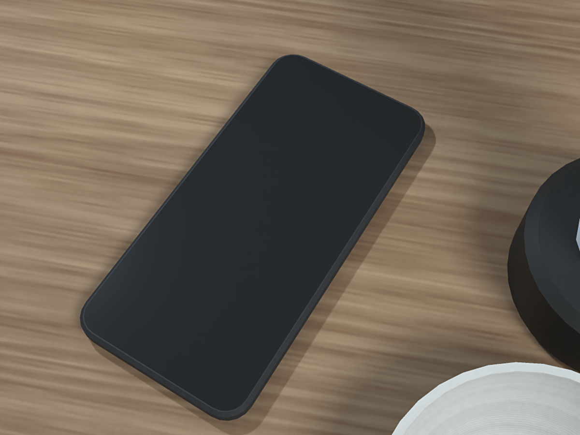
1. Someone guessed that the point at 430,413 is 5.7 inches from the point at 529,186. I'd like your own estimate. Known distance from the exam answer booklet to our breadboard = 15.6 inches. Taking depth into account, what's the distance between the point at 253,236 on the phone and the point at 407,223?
approximately 2.5 inches
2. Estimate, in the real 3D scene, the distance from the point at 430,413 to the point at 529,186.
approximately 4.7 inches
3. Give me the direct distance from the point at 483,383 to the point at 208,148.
approximately 5.8 inches
